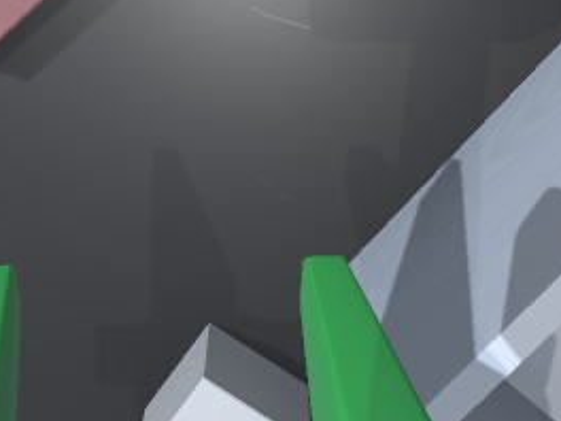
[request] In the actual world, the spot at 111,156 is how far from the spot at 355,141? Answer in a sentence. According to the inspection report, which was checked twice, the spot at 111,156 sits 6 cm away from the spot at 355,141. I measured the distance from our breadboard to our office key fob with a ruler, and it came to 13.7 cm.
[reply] The vector from the spot at 111,156 to the spot at 355,141 has a length of 6 cm.
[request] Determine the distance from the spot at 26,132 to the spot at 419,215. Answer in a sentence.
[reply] As the crow flies, the spot at 26,132 to the spot at 419,215 is 9.7 cm.
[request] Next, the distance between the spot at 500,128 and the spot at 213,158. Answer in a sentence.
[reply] From the spot at 500,128 to the spot at 213,158 it is 6.8 cm.
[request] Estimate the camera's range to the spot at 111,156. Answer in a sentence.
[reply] Relative to the camera, the spot at 111,156 sits at a depth of 29.4 cm.
